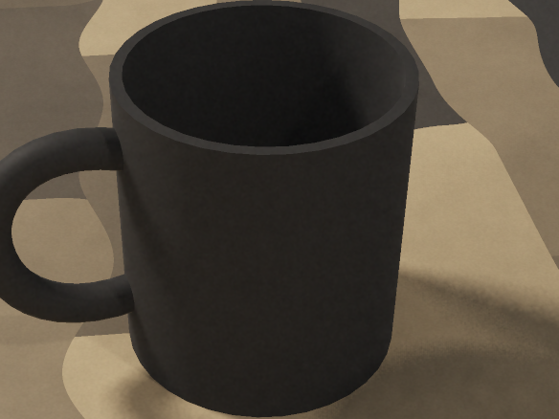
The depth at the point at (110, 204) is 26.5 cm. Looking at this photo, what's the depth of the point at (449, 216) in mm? 264 mm
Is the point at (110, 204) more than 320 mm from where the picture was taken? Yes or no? No
